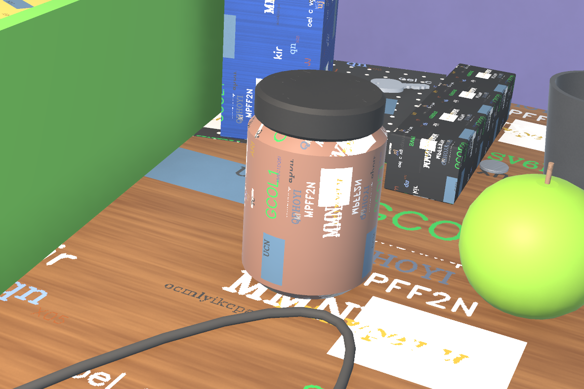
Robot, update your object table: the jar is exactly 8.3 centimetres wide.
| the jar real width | 8.3 centimetres. |
